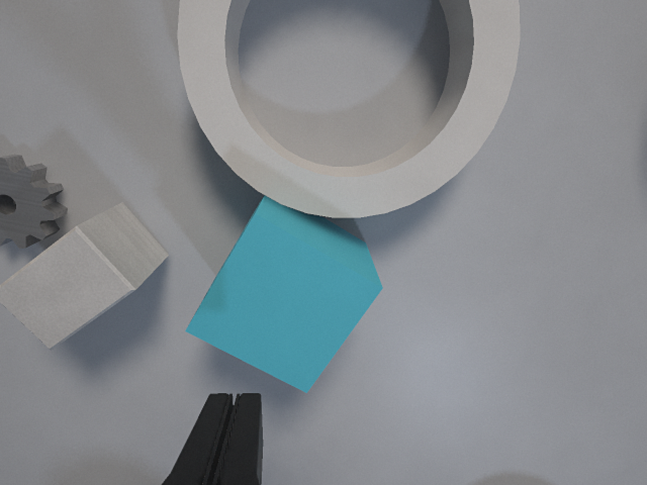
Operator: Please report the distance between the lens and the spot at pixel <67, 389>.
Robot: Looks like 193 millimetres.
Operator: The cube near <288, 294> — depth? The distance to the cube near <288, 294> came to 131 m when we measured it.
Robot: 131 m can't be right. It looks like about 131 millimetres.
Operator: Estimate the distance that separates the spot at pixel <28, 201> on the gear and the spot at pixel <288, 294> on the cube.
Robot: Around 106 millimetres.
